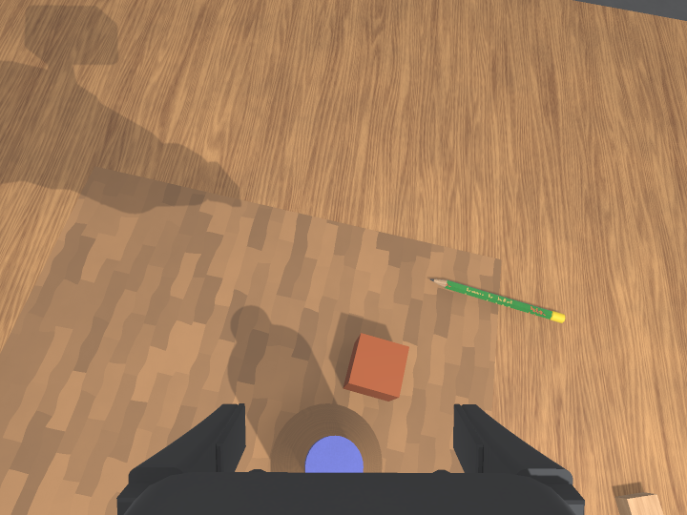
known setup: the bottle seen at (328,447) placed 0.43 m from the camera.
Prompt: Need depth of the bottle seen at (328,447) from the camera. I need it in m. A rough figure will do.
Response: 0.43 m

